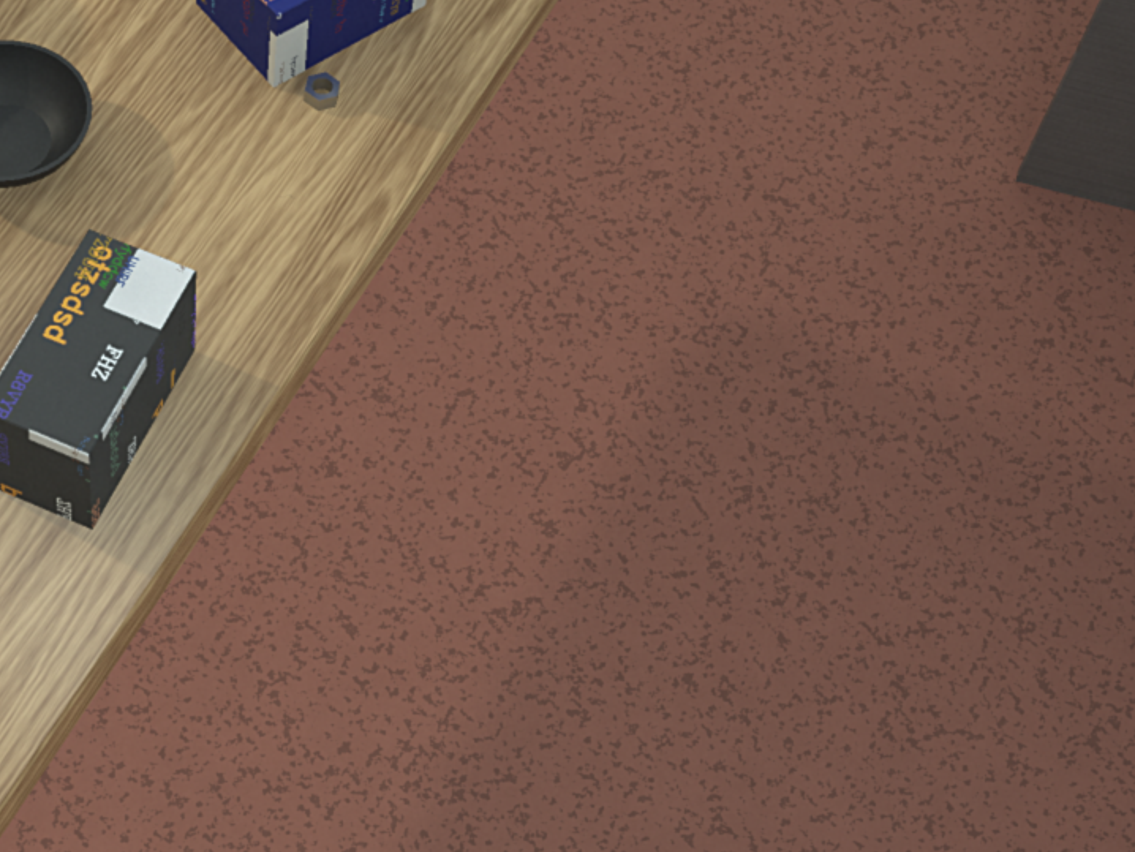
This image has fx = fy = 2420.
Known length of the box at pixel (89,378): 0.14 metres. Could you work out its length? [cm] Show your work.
Physical size = 14.0 cm (your figure)
So the length is 14.0 cm.
